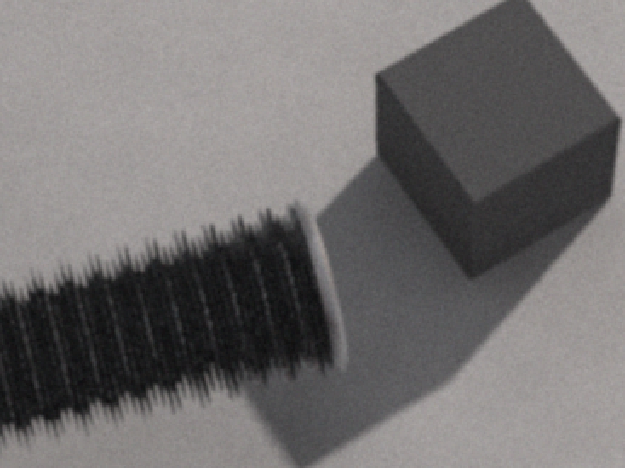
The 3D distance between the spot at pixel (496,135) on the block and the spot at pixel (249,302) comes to 3.9 cm.
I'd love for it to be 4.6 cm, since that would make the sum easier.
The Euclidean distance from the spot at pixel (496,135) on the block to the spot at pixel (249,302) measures 3.9 cm.
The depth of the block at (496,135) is 36.6 cm.
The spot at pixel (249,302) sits 34.6 cm from the camera.
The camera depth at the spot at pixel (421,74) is 37 cm.
